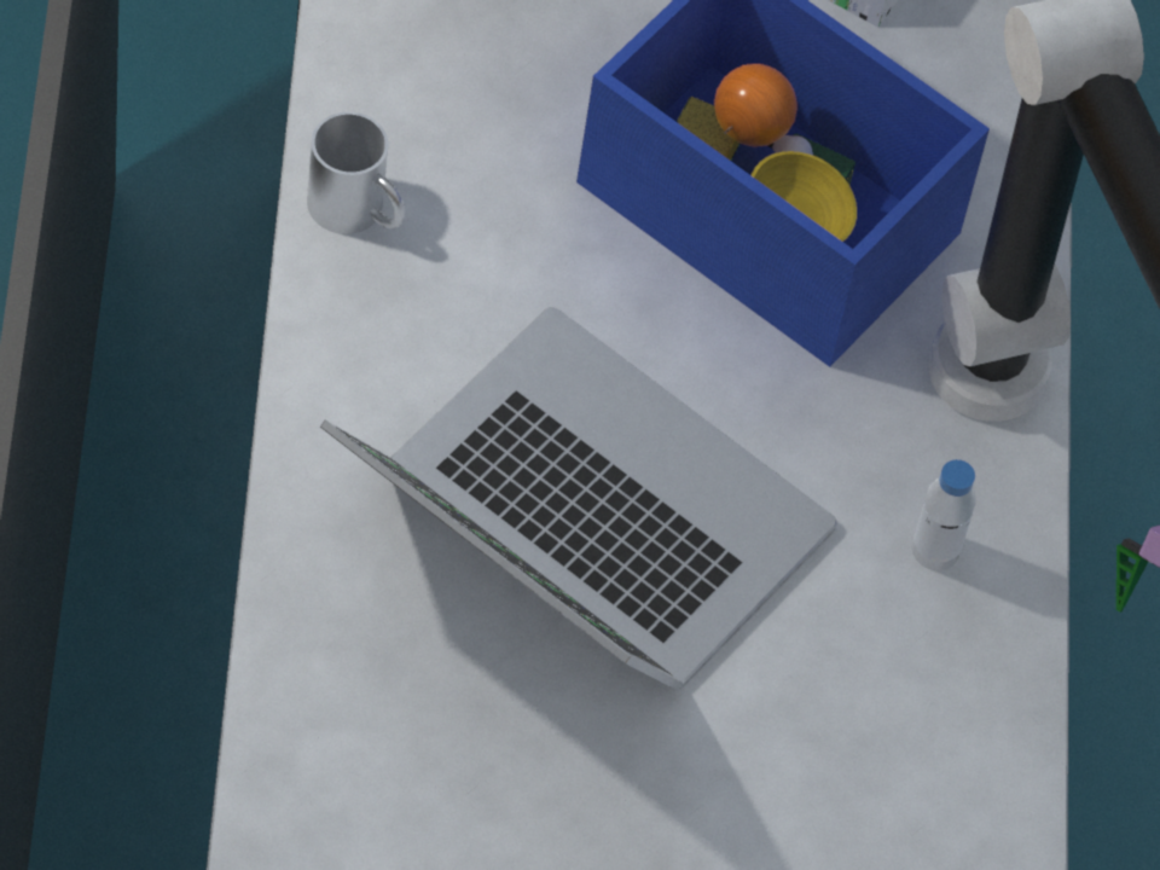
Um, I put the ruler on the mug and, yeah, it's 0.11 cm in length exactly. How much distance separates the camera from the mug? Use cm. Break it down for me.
0.11 cm can't be right, so I'll go by the picture.
Physical size ≈ 11.2 cm
Edges: (345, 113), (358, 231)
Size in pixels = √((358 - 345)² + (231 - 113)²) = 119 px
Focal length ≈ 4990 px
Distance from the camera = focal length × physical size / size in pixels = 4990 × 11.2 / 119 = 469.6 cm
